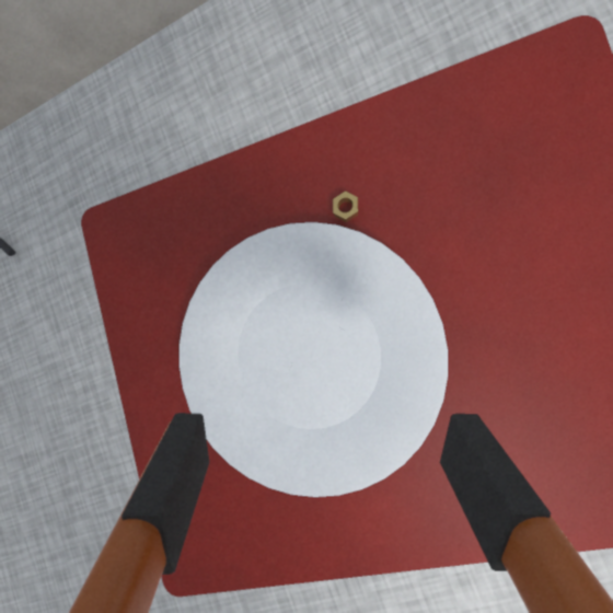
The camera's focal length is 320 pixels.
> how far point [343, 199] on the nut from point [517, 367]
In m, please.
0.154
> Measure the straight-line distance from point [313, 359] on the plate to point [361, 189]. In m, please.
0.121
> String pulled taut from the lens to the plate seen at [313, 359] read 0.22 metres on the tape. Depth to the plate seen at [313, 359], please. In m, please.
0.22
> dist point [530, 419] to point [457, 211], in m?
0.139
